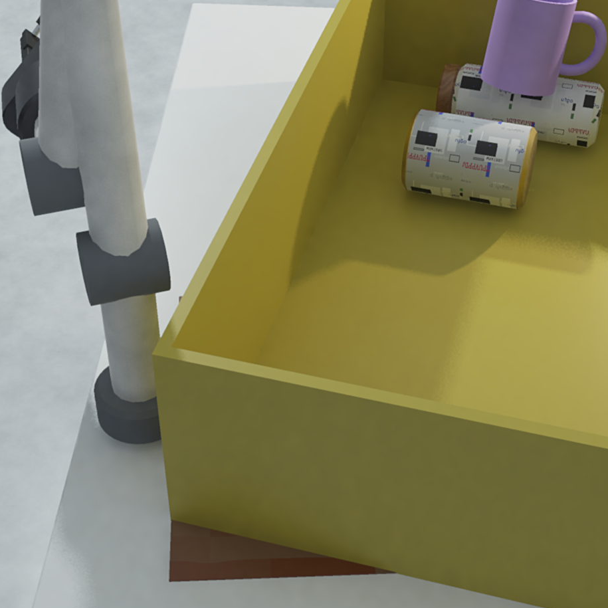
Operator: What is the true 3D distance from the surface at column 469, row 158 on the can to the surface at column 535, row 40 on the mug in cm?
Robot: 12.1 centimetres.
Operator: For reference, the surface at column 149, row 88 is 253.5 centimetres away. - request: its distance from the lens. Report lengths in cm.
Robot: 253.5 centimetres.
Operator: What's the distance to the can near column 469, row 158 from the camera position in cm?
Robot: 124.2 centimetres.
